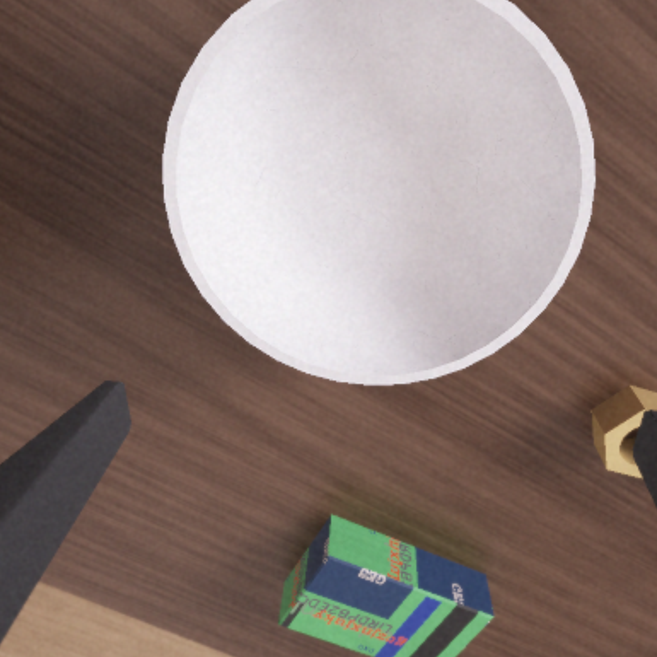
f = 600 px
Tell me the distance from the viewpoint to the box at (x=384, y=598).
It's 8.6 inches away.

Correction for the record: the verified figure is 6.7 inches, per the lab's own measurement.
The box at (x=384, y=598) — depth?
The camera is 6.7 inches from the box at (x=384, y=598).

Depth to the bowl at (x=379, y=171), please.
5 inches.

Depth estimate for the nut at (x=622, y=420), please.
The depth is 5.7 inches.

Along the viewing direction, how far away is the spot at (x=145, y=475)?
The camera is 6.9 inches from the spot at (x=145, y=475).

